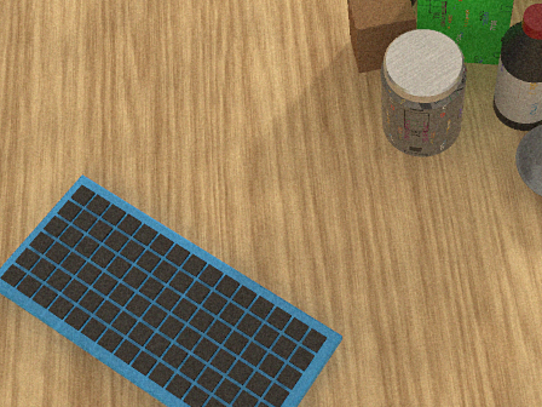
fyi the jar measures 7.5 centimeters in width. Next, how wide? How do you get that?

Actual size ~ 7.5 cm (your figure)
Answer: 7.5 cm
